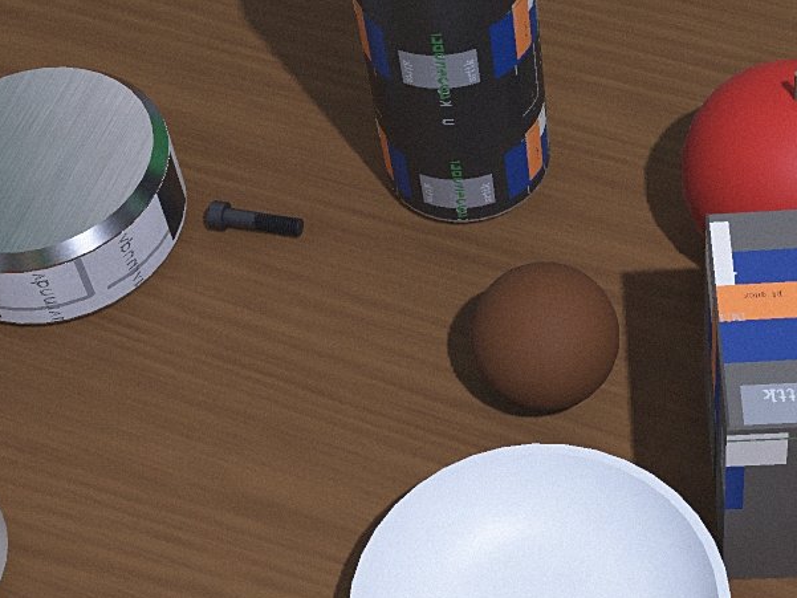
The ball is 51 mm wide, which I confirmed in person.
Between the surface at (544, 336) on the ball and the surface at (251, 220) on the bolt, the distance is 152 mm.
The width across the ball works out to 51 mm.
